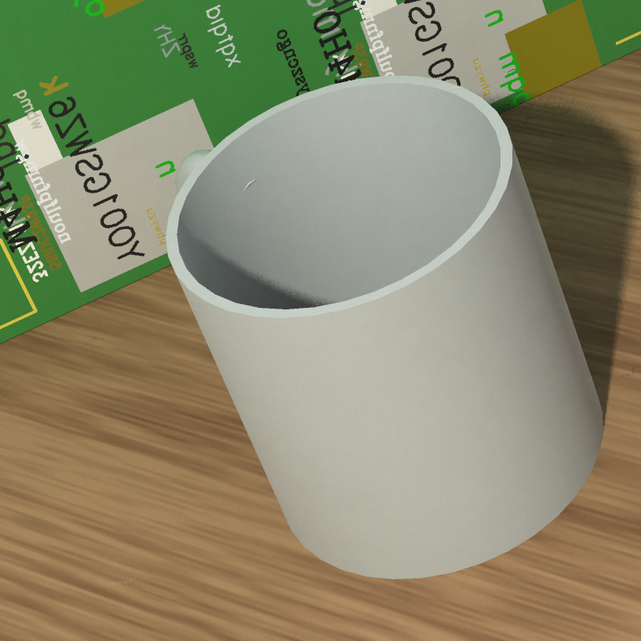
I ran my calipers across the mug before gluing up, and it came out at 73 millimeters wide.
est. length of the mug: 108 millimeters.
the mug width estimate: 73 millimeters.
